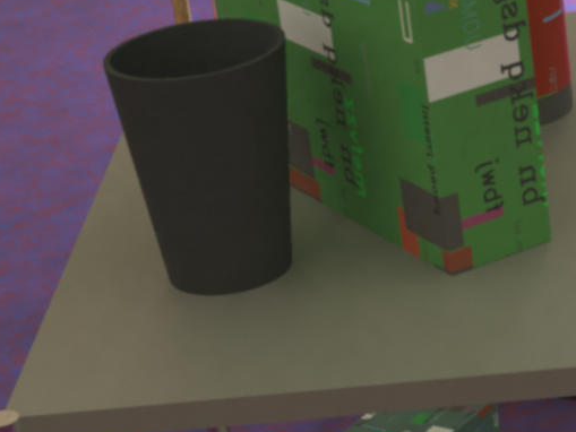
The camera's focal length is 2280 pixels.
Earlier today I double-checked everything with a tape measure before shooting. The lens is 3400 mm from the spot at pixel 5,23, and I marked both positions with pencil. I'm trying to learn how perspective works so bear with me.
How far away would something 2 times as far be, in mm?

6800 mm

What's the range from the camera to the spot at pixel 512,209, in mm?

1378 mm

